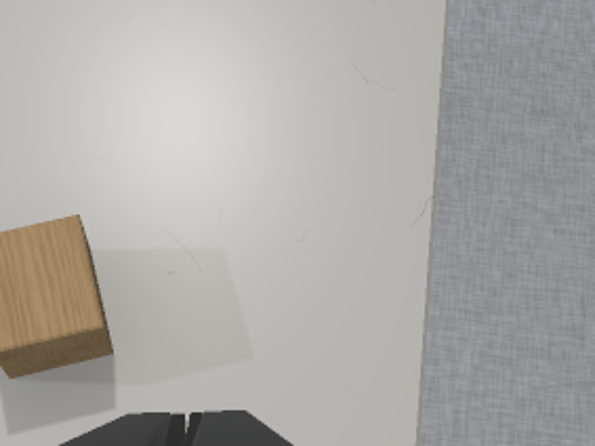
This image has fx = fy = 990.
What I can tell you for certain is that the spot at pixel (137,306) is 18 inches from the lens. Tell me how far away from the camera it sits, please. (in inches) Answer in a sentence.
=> You said it's 18 inches.
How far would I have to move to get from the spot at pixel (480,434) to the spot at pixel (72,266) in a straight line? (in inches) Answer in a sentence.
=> It comes to 39.1 inches.
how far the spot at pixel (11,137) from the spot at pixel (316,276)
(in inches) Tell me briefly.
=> Straight line: 6.6 inches.
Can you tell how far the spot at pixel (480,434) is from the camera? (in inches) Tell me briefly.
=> Depth: 51.9 inches.
